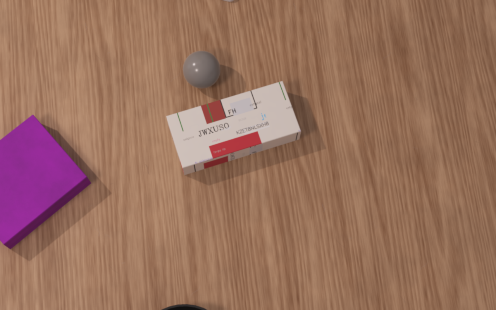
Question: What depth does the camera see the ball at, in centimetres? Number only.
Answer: 121.4

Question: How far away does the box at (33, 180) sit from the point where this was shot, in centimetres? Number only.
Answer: 117.9

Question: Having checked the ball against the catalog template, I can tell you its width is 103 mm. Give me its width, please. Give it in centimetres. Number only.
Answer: 10.3

